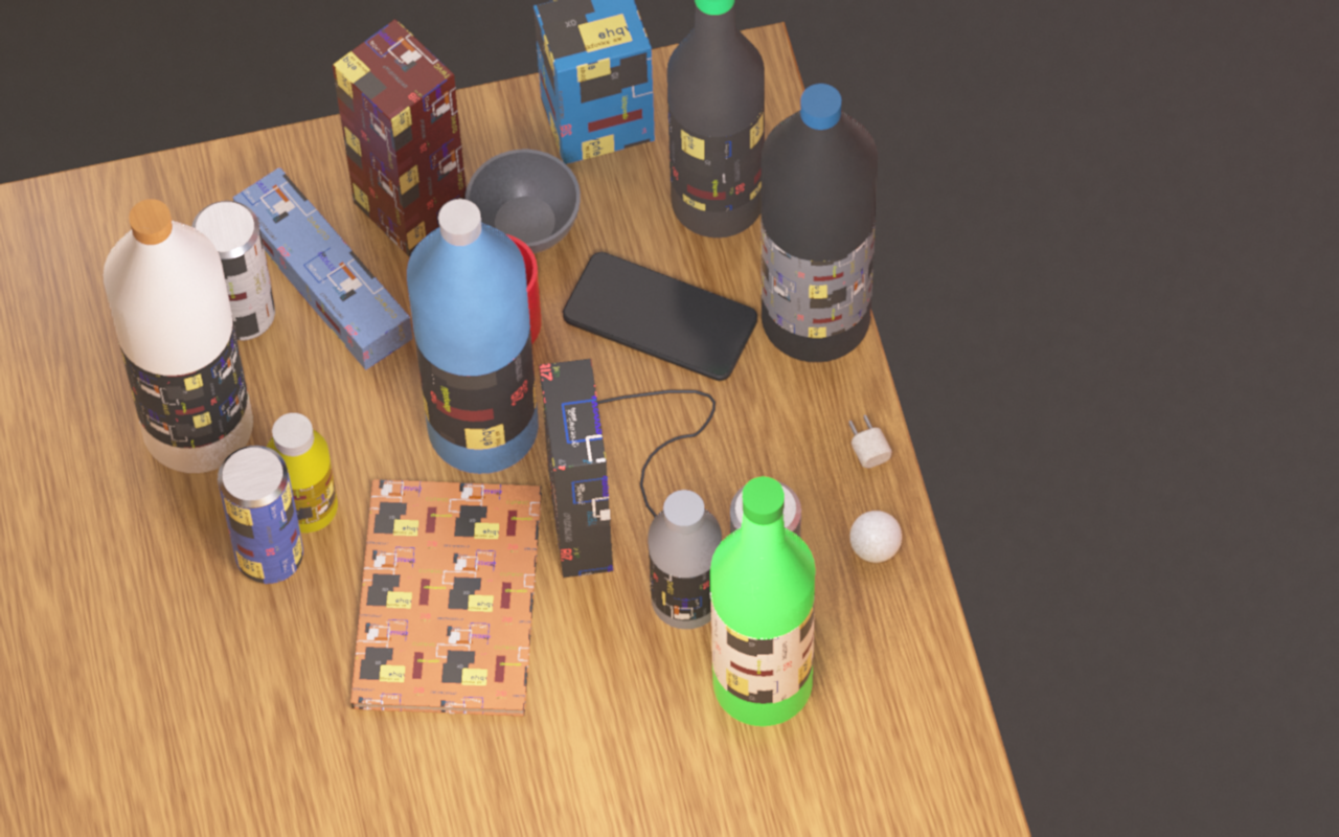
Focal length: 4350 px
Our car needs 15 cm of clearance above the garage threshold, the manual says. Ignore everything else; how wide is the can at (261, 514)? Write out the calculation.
Distance from the camera ≈ 328.4 cm
Endpoints: (227, 521), (294, 508)
Apparent size = √((294 − 227)² + (521 − 508)²) = 68 px
True size = distance from the camera × apparent size ÷ focal length = 328.4 × 68 ÷ 4350 = 5.1 cm
